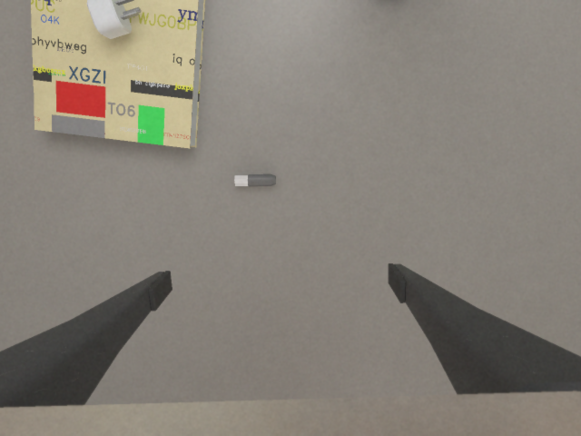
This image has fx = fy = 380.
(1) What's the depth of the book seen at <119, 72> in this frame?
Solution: The camera is 38.1 centimeters from the book seen at <119, 72>.
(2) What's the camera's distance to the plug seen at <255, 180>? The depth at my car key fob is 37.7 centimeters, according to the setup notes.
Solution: 42 centimeters or so.
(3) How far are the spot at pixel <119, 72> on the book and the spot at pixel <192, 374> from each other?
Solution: It comes to 36.9 centimeters.
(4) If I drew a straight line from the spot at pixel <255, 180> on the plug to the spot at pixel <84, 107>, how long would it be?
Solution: About 18.9 centimeters.
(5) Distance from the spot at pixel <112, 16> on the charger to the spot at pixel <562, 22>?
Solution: 45.2 centimeters
